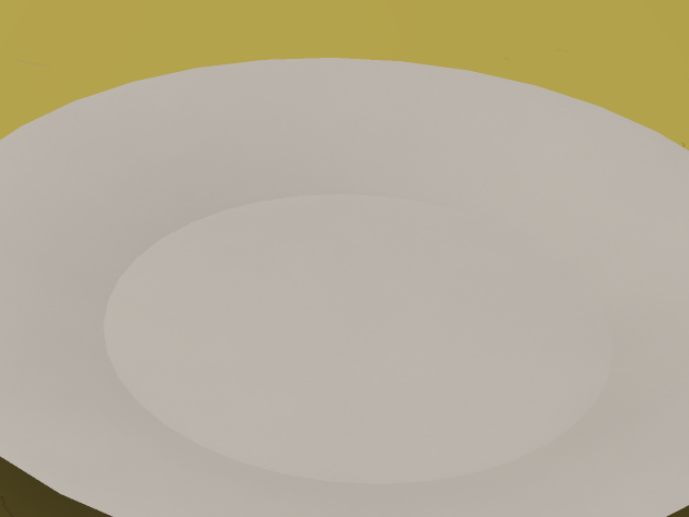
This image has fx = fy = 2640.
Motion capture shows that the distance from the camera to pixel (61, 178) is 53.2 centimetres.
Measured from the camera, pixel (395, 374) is 49.5 centimetres away.
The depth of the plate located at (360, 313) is 51.1 centimetres.
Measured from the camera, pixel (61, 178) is 53.2 centimetres away.
